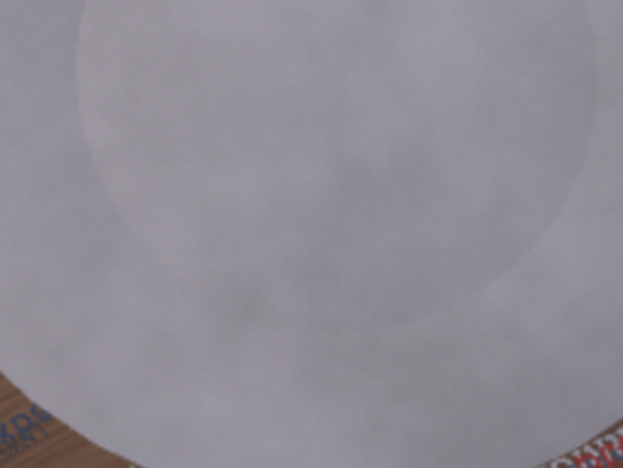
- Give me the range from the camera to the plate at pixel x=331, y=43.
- 258 millimetres
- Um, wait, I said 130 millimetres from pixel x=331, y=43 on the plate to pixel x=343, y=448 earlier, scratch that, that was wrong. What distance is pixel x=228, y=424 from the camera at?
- 293 millimetres
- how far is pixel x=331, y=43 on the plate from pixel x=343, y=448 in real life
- 125 millimetres
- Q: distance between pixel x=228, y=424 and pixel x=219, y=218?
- 65 millimetres
